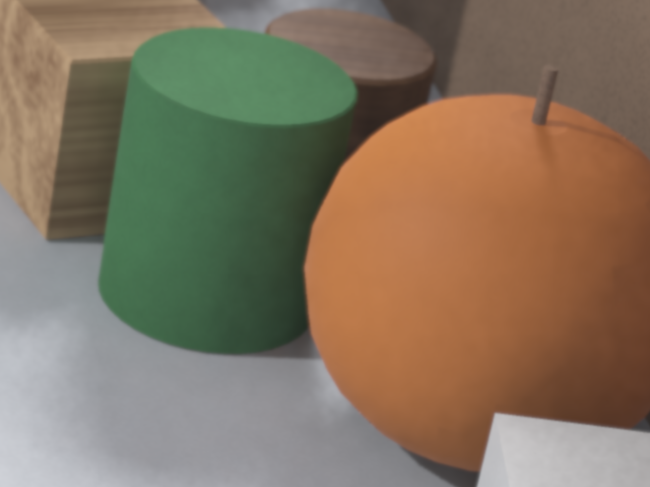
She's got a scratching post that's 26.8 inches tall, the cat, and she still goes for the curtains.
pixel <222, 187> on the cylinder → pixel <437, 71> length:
5.9 inches.
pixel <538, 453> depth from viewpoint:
14.9 inches.
